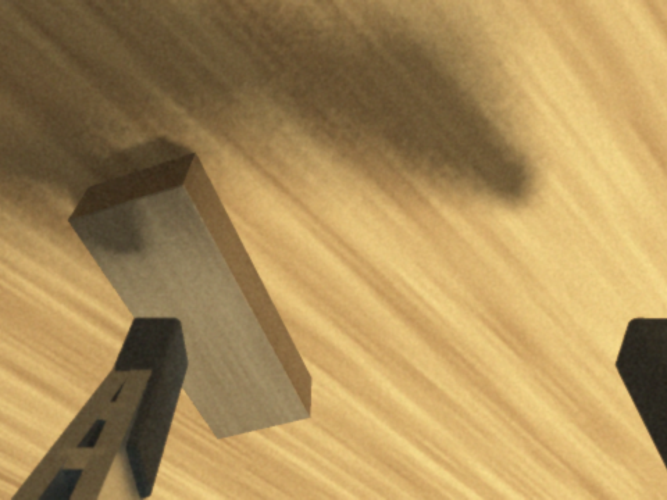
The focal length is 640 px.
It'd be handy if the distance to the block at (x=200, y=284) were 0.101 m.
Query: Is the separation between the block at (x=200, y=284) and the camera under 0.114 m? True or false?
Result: False.
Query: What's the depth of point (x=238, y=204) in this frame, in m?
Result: 0.143 m.
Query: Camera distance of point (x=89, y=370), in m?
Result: Around 0.172 m.
